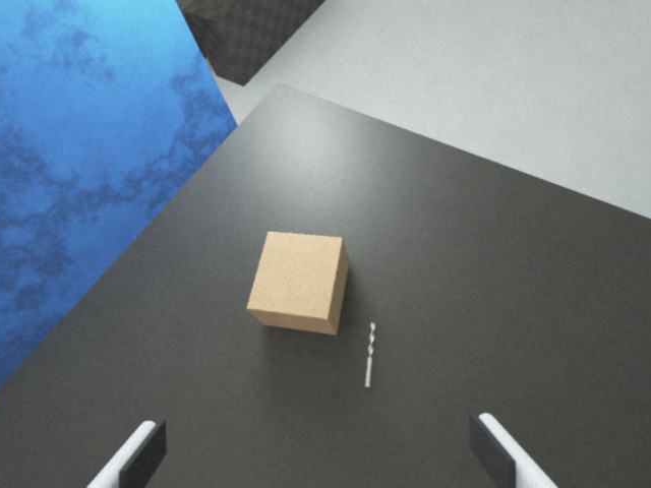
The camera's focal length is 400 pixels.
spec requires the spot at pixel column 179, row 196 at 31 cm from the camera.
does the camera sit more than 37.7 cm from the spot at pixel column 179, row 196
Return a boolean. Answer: true
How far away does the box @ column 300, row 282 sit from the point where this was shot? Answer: The depth is 37.4 cm.
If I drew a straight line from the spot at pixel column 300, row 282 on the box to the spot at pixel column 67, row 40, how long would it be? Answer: About 44.5 cm apart.
